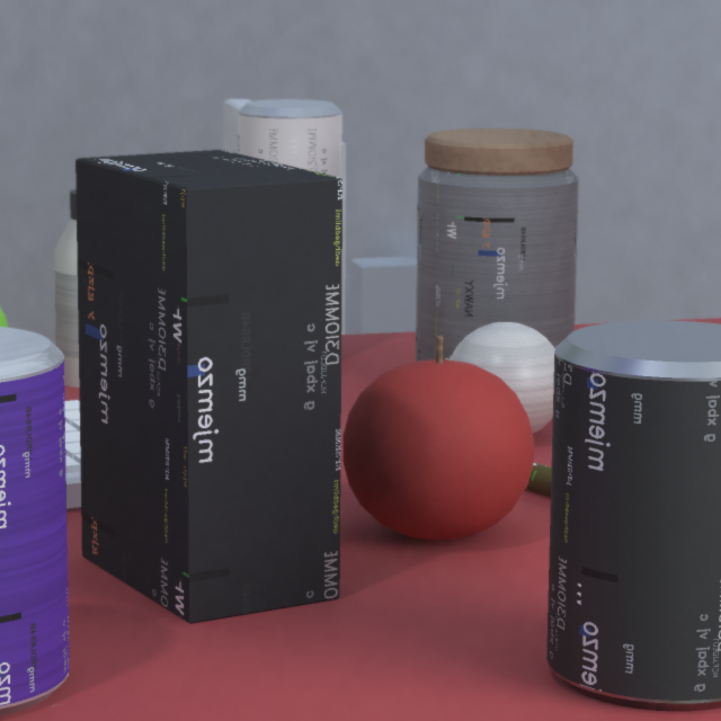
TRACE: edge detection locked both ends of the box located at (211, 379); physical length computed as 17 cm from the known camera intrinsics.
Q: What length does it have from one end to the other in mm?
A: 170 mm
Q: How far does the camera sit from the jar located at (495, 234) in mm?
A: 1102 mm
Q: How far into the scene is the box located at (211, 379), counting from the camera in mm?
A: 790 mm
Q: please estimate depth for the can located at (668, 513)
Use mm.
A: 707 mm
